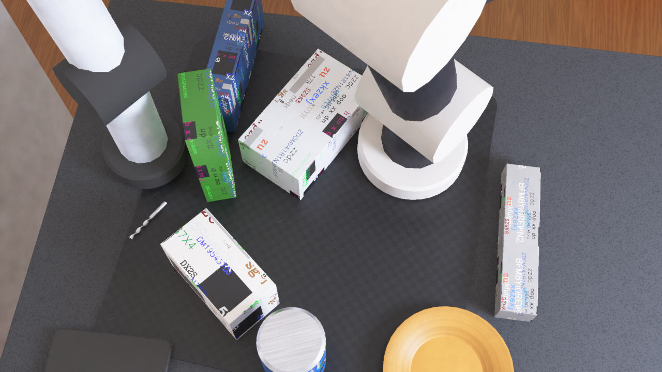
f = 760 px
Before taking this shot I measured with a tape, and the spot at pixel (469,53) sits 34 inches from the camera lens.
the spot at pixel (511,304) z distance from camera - 28 inches.
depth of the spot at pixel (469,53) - 34 inches.
